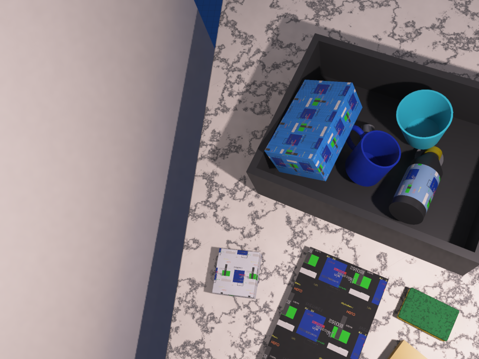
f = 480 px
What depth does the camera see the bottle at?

The distance between the lens and the bottle is 79.5cm.

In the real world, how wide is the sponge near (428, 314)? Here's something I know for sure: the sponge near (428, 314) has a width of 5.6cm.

Edge to edge, the sponge near (428, 314) spans 5.6cm.

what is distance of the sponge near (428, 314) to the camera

The sponge near (428, 314) sits 78.8cm from the camera.

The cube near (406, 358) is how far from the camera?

The cube near (406, 358) sits 75.1cm from the camera.

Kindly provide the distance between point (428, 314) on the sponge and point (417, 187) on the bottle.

A string stretched from point (428, 314) on the sponge to point (417, 187) on the bottle would measure 21.1cm.

